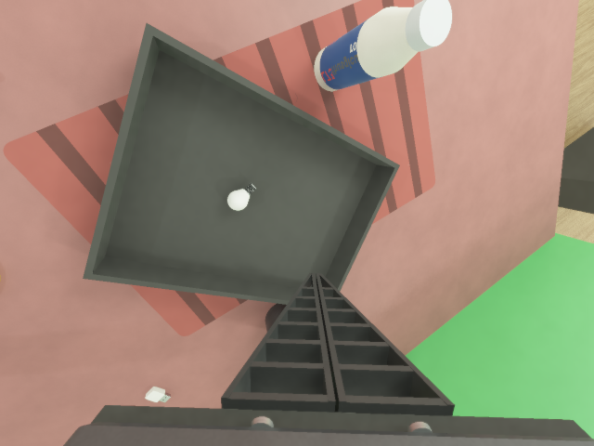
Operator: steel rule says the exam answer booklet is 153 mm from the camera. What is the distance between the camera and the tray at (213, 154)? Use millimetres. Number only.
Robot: 283
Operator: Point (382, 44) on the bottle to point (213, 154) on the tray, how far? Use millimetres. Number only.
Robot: 199
